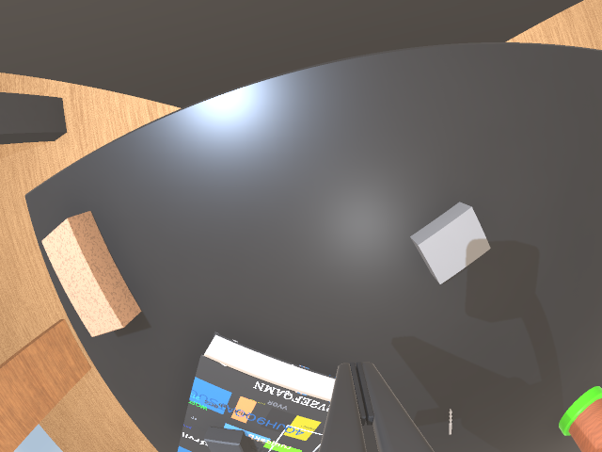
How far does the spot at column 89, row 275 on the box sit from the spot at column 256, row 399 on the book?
About 16.7 centimeters, straight-line.
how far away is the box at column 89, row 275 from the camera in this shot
18.8 centimeters from the camera.
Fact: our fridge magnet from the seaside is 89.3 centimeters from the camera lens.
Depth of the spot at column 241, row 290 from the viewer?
Estimated at 21.1 centimeters.
